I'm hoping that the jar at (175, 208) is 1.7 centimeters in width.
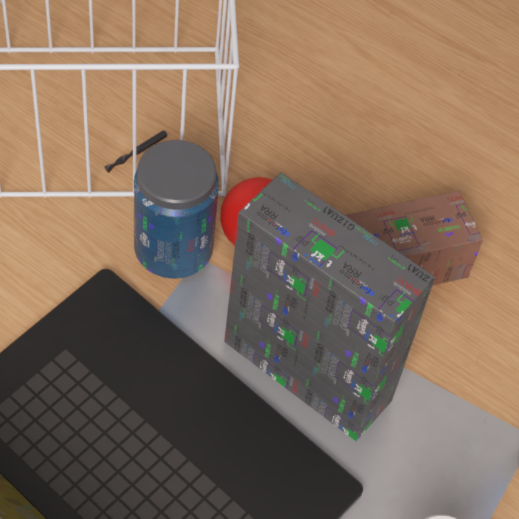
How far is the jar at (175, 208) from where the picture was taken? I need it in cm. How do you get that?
Physical size ~ 8.2 cm
Endpoints: (133, 208), (216, 208)
Size in the image = 216 - 133 = 83 px
Focal length ~ 1320 px
Distance = focal length * physical size / size in the image = 1320 * 8.2 / 83 = 130.4 cm
